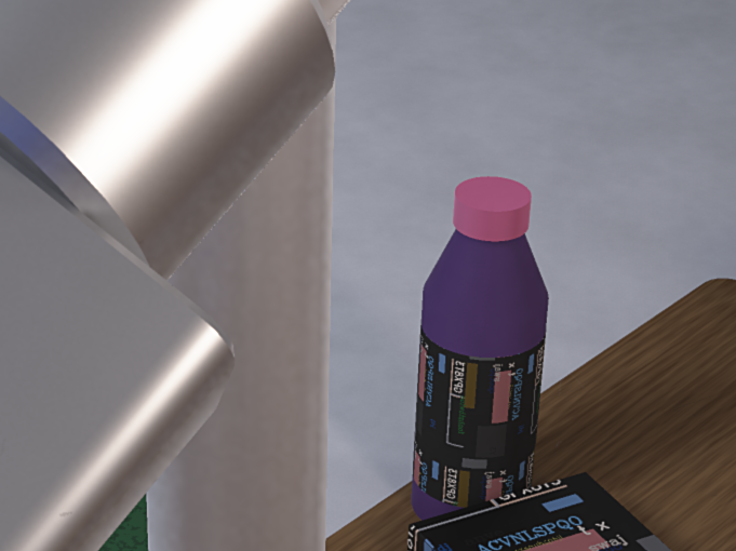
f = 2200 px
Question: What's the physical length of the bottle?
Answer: Probably 5.4 in.

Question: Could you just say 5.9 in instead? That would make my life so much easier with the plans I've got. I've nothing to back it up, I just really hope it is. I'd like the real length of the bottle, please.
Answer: Looks like 5.4 in.

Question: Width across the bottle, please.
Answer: roughly 1.9 in

